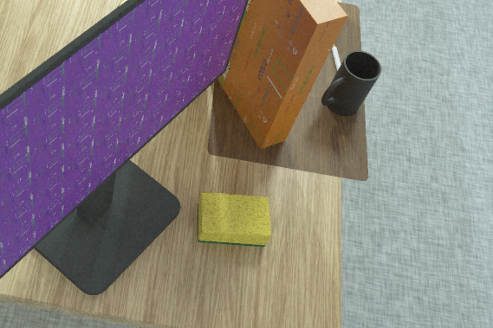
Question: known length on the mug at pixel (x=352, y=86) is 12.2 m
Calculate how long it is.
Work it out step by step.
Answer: 12.2 m can't be right, so I'll go by the picture.
Distance ~ 123.3 cm
Edge pixels: (335, 113), (369, 54)
Apparent size = sqrt((369 - 335)**2 + (113 - 54)**2) = 68 px
Focal length ~ 680 px
Real size = distance * apparent size / focal length = 123.3 * 68 / 680 = 12.3 cm
